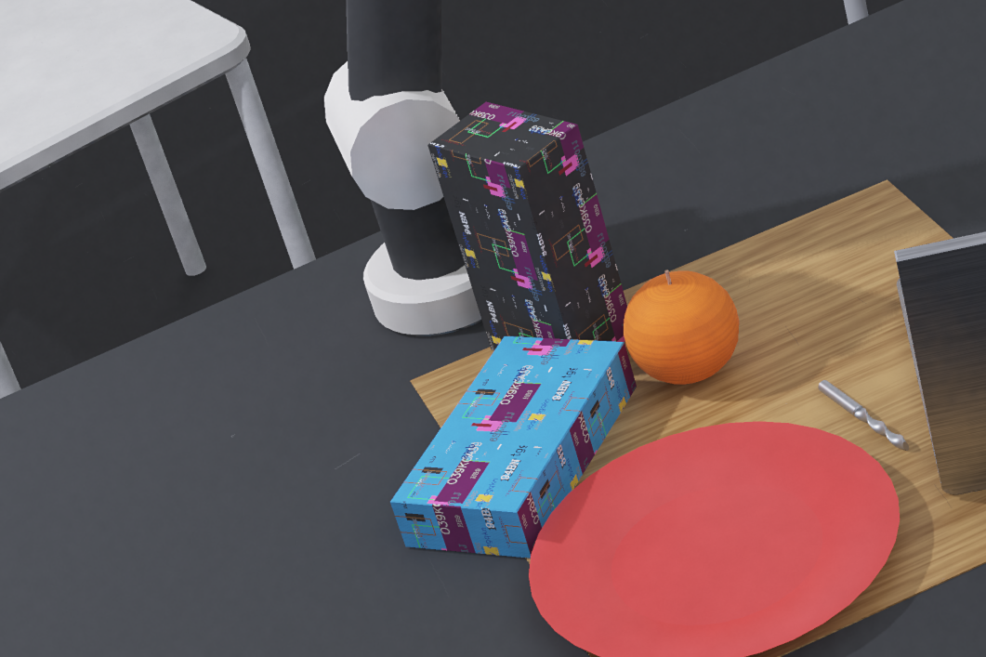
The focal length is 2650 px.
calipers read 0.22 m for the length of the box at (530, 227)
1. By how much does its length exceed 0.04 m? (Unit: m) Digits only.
0.18
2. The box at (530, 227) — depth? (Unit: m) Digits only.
2.34
